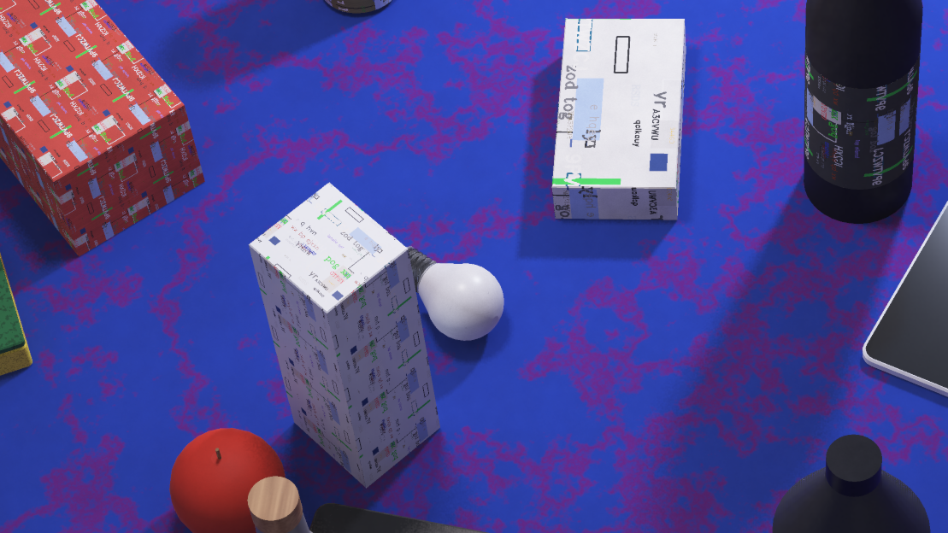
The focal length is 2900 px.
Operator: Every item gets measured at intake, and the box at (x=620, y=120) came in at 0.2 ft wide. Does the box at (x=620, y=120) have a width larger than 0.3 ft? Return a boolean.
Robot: false
